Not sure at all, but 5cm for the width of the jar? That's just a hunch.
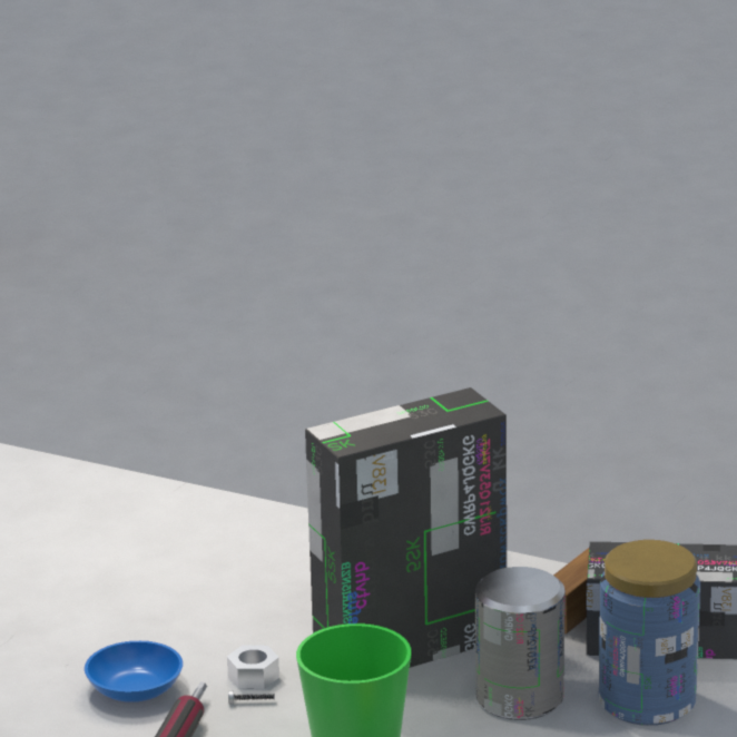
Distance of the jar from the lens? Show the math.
Actual size: about 7.9 cm
Opposite edges: (600, 631), (697, 633)
Size in the image = sqrt((697 - 600)^2 + (633 - 631)^2) = 97 px
Focal length: about 3060 px
Distance from the camera = focal length * actual size / size in the image = 3060 * 7.9 / 97 = 249.2 cm
